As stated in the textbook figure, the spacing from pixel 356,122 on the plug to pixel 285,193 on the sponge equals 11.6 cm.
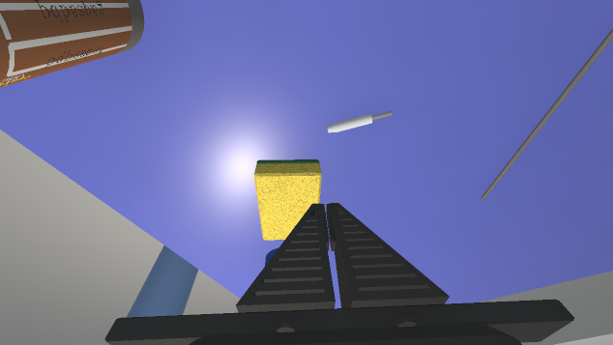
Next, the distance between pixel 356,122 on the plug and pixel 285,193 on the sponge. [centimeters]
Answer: 11.6
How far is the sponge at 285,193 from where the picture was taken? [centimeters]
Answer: 27.6
